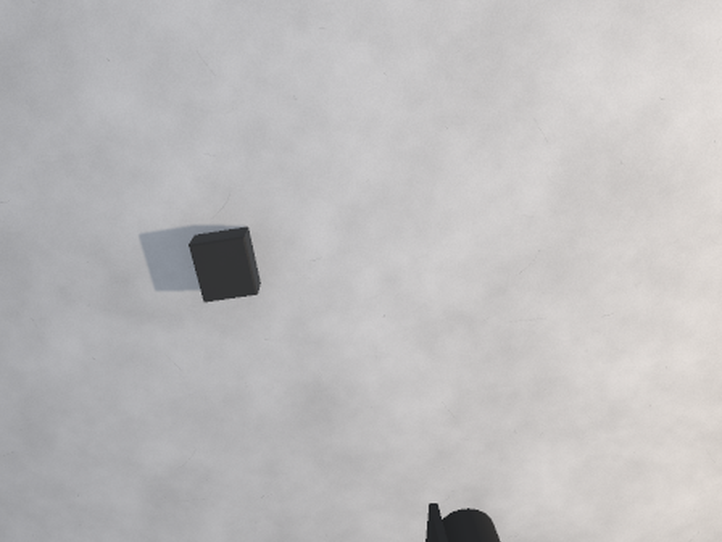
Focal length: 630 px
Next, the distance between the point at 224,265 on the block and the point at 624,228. Straight line: 20.9 centimeters.
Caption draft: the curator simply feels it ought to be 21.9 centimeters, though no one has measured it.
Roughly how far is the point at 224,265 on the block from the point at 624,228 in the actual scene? The distance is about 20.9 centimeters.
